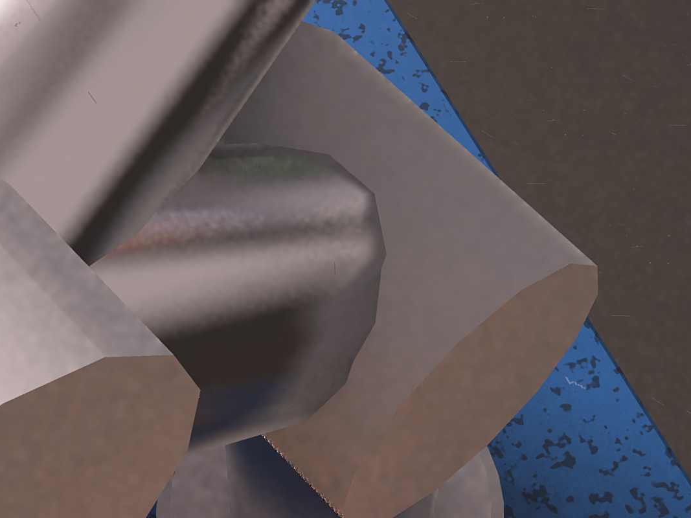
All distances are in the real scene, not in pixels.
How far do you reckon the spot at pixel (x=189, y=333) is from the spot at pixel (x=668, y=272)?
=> 1.367 m
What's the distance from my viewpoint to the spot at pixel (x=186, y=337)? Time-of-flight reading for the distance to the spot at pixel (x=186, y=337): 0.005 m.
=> About 0.282 m, going by the photo. Is 0.005 m a typo?
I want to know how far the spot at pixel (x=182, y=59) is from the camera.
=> 0.285 m
